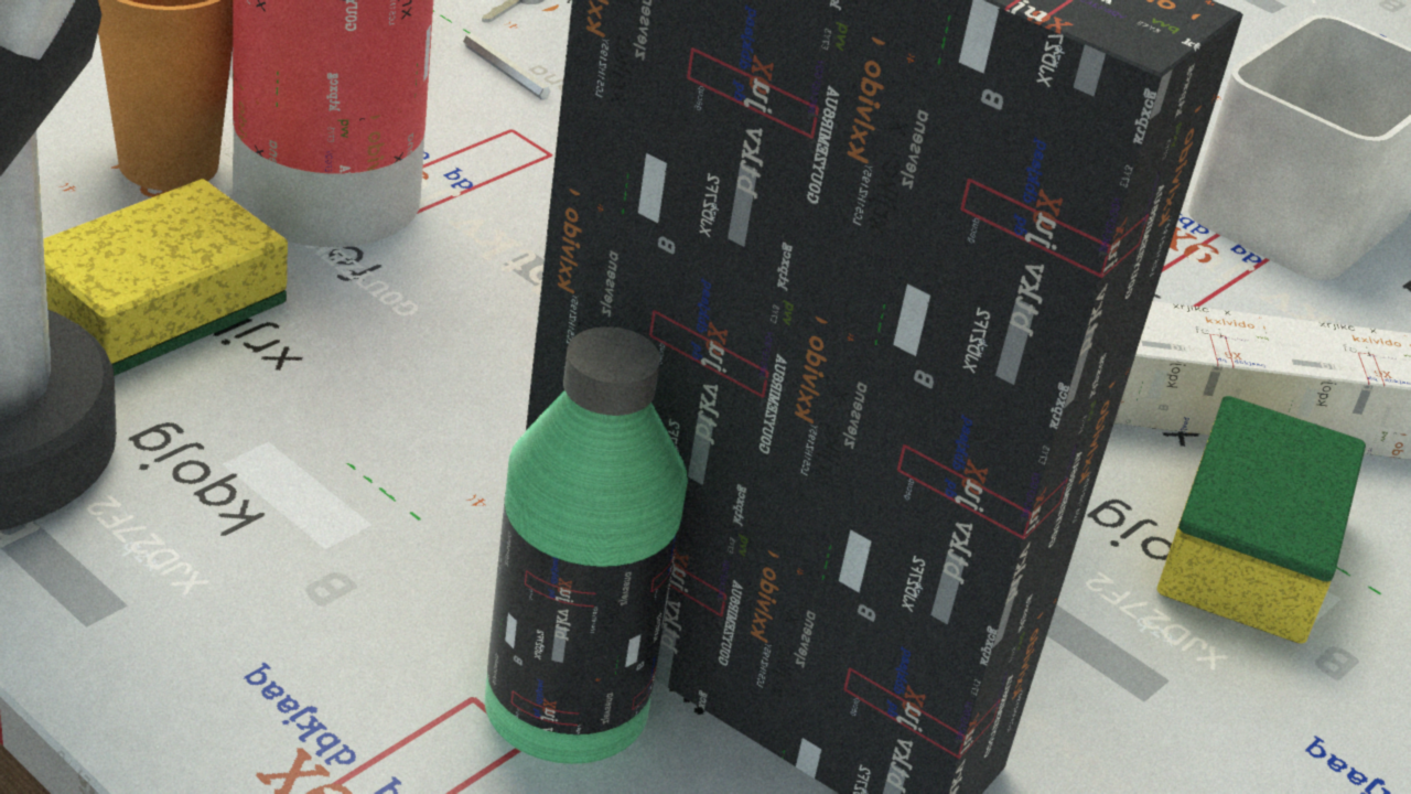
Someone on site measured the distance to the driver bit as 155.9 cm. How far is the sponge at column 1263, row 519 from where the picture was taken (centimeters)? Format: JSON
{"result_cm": 118.7}

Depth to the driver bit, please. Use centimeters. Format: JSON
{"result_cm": 155.9}

